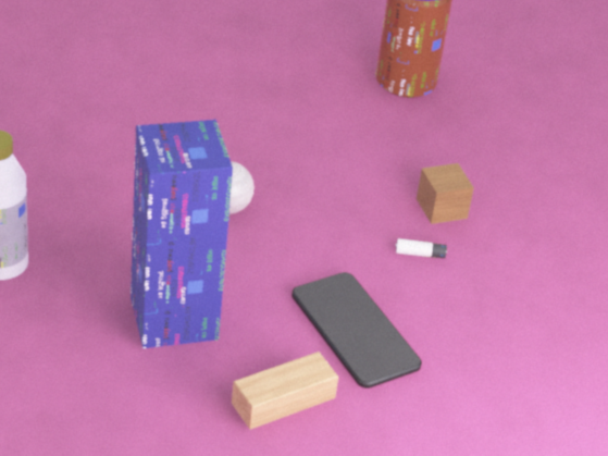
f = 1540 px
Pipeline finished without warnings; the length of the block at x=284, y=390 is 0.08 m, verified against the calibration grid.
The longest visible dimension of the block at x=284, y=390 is 0.08 m.
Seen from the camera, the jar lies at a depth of 1.46 m.
